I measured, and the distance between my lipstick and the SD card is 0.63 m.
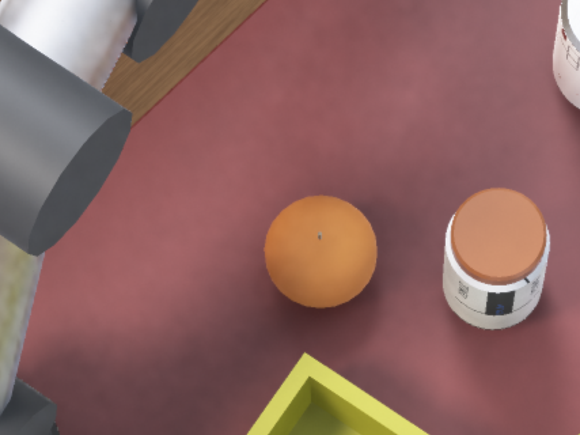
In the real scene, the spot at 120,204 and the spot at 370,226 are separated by 0.17 m, point to point.
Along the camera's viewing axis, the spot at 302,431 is 2.15 m out.
